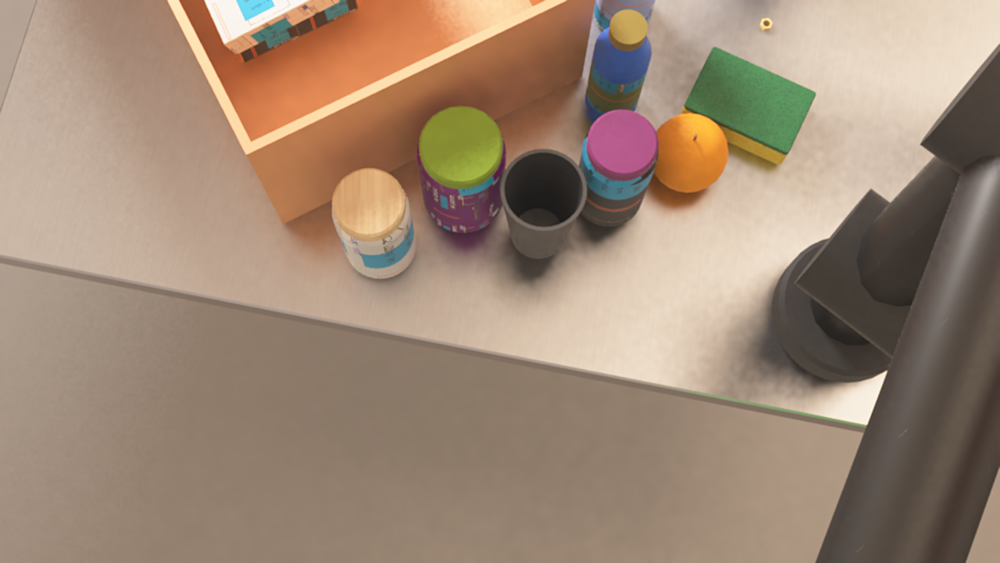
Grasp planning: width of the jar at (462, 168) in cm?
6.8 cm

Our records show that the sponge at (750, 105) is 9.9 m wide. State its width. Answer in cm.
I think there's been a mix-up: it looks like 9.9 cm, not 9.9 m.

